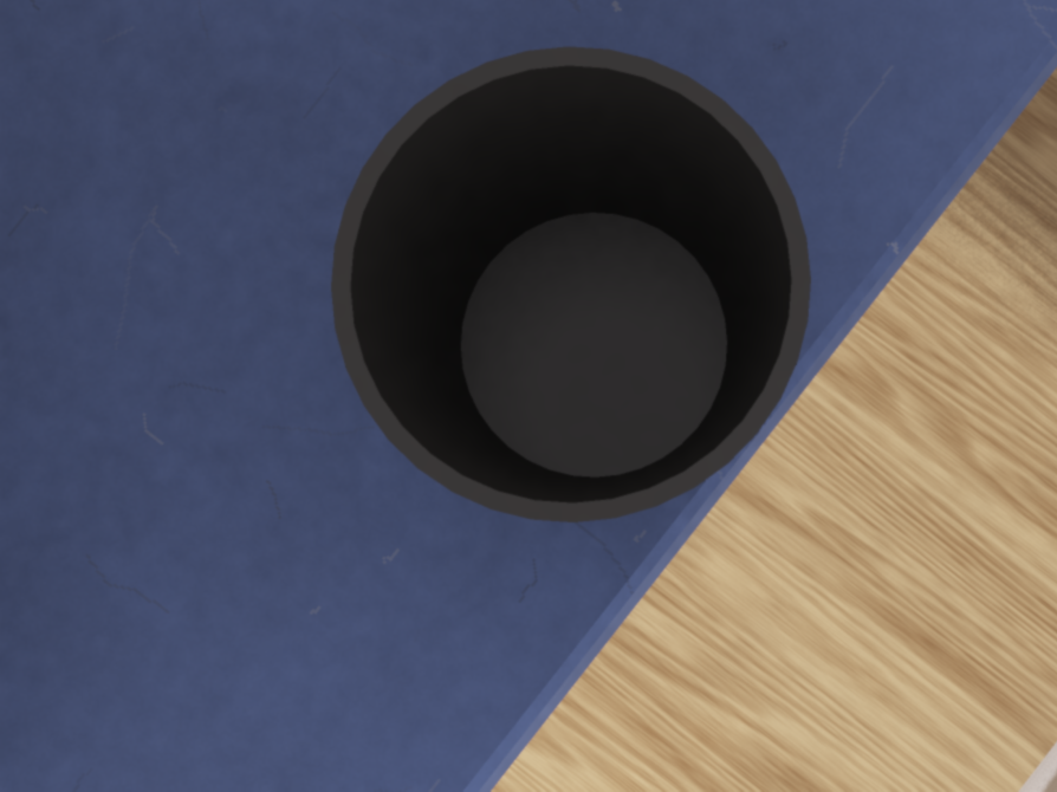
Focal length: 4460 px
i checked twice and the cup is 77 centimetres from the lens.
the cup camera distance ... 77 centimetres.
